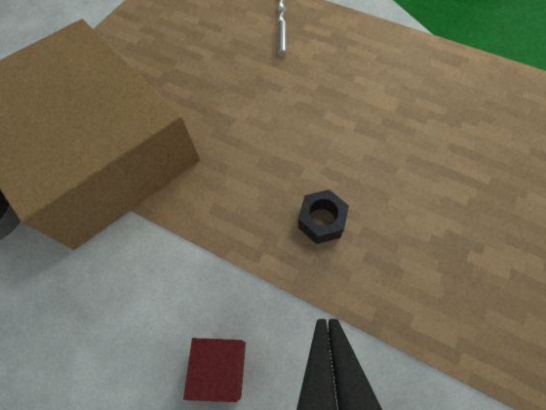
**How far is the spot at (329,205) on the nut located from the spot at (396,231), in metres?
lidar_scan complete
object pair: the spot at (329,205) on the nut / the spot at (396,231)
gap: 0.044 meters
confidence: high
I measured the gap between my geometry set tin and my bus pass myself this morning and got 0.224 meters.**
0.044 meters

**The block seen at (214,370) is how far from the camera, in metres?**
Approximately 0.152 meters

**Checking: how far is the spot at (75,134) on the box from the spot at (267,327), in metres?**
Approximately 0.146 meters

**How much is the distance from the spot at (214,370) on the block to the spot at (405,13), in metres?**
Approximately 0.309 meters

